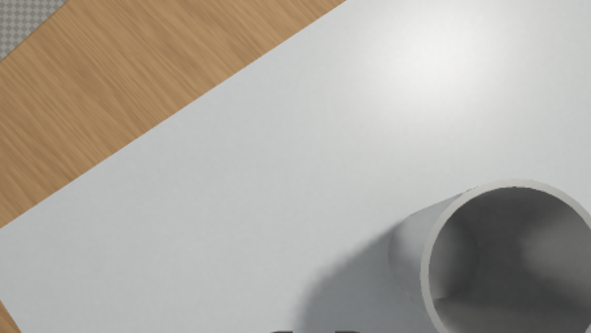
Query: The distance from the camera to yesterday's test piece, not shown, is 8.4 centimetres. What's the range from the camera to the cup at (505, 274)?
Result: Roughly 28 centimetres from the viewpoint.
